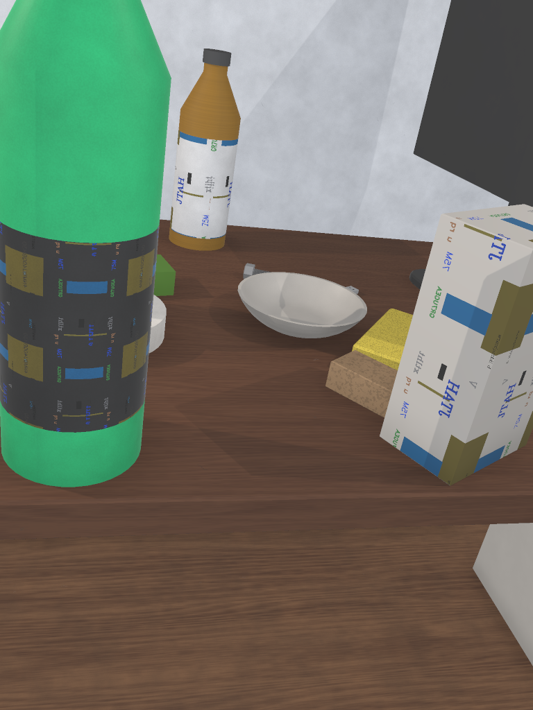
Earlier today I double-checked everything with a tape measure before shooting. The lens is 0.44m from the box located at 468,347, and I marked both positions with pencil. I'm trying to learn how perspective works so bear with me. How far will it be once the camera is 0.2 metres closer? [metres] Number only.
0.24
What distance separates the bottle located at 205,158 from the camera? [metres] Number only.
0.763
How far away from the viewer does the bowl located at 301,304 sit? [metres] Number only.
0.703
